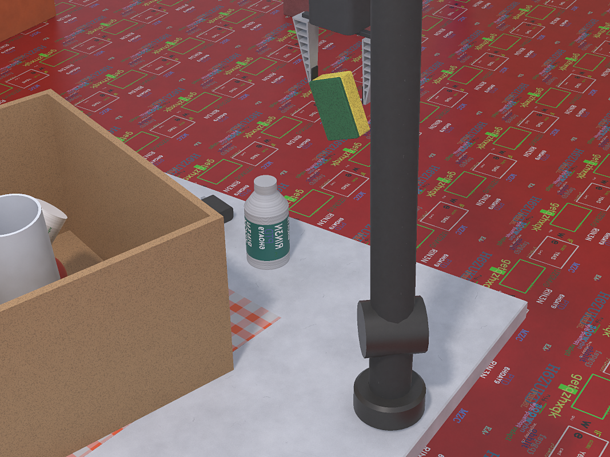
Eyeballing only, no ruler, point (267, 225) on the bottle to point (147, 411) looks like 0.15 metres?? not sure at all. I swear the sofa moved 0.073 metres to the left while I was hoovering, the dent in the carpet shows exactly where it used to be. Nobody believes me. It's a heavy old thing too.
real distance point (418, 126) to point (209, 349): 0.381 metres
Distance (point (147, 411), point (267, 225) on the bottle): 0.313 metres
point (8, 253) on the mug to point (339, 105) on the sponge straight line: 0.515 metres
